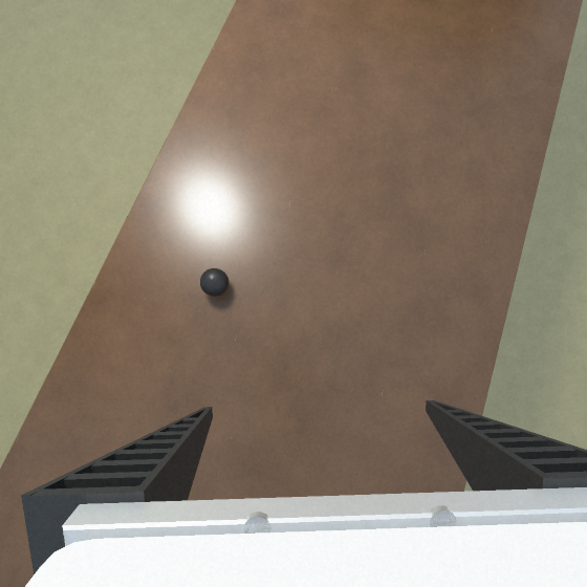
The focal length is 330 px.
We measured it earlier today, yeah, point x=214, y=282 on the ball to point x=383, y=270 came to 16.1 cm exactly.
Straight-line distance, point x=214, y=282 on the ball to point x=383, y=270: 16.1 cm.
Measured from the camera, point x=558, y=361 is 90.8 cm away.
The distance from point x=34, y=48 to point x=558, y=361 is 183.1 cm.
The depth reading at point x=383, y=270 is 32.1 cm.
